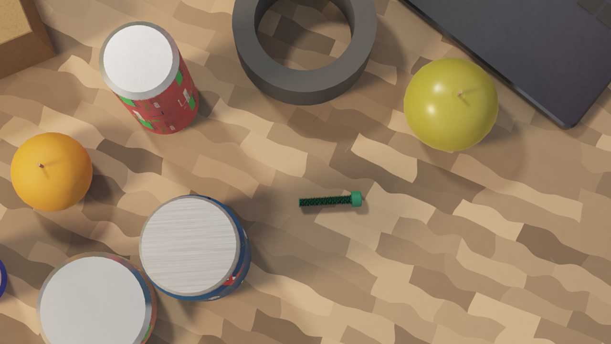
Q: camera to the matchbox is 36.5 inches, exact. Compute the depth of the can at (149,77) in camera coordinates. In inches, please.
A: 24.2 inches.
